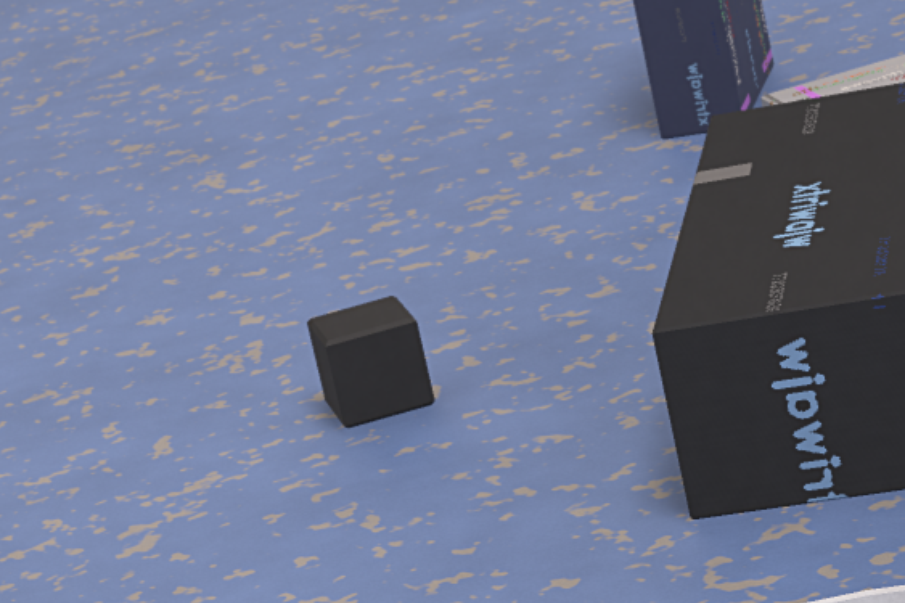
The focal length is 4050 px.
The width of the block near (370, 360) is 0.031 m.
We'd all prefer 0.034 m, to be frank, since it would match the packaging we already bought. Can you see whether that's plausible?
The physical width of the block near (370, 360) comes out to 0.031 m.
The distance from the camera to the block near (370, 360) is 1.178 m.
